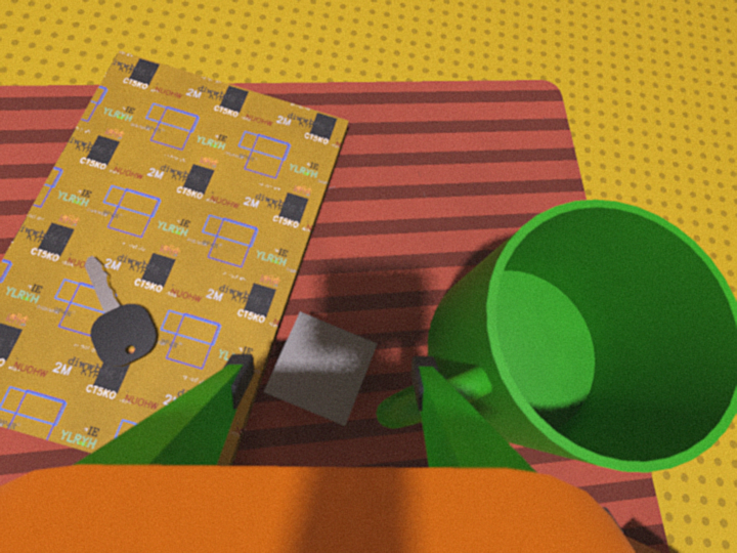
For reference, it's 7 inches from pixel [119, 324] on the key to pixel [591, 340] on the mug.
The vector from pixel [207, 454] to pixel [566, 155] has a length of 8 inches.
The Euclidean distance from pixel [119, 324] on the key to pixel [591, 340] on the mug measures 7 inches.
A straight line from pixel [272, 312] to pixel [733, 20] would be 11 inches long.
